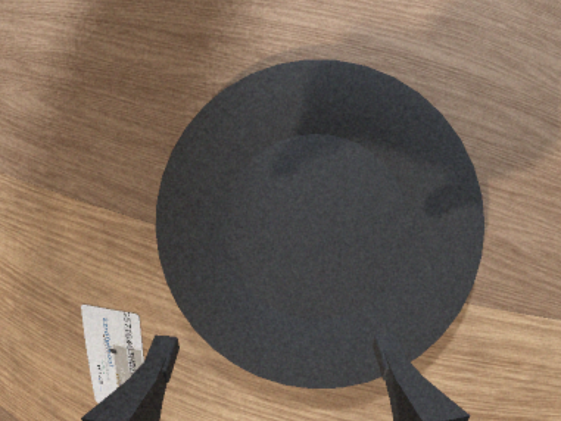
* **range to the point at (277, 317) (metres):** 0.22
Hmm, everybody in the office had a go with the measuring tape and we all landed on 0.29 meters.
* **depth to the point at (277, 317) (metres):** 0.29
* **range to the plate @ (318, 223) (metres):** 0.28
